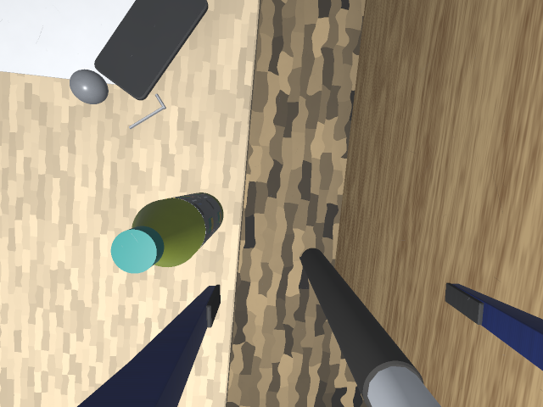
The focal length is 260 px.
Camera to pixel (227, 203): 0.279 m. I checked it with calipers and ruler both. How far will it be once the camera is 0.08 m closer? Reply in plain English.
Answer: Going by the figure you gave, it's 0.199 m.
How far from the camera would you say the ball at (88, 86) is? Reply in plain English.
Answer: The depth is 0.237 m.
